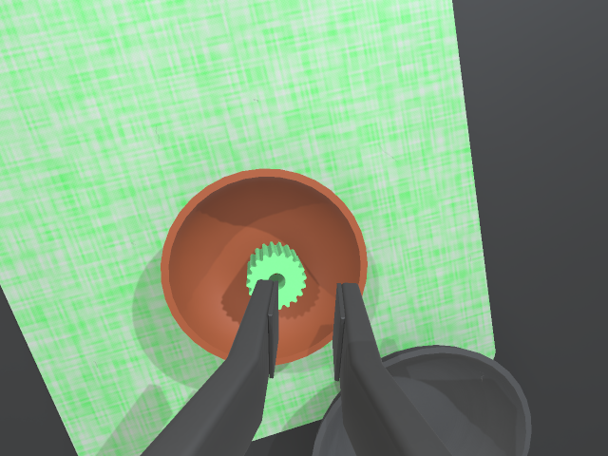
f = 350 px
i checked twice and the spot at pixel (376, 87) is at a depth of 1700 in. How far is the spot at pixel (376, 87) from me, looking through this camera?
About 6.2 in, going by the photo. Is 1700 in a typo?

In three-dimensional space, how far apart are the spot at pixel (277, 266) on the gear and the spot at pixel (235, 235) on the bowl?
1.1 in.

